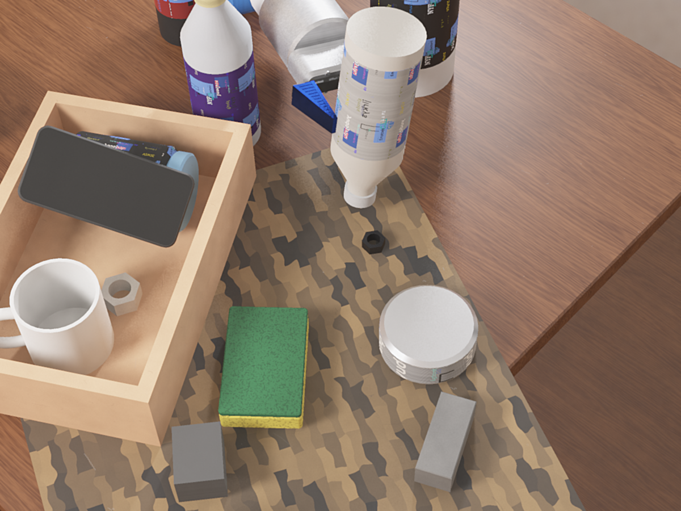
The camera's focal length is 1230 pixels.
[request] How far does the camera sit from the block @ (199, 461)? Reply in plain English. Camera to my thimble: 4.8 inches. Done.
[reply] 38.9 inches.
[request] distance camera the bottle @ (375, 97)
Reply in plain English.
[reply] Roughly 40.5 inches from the viewpoint.
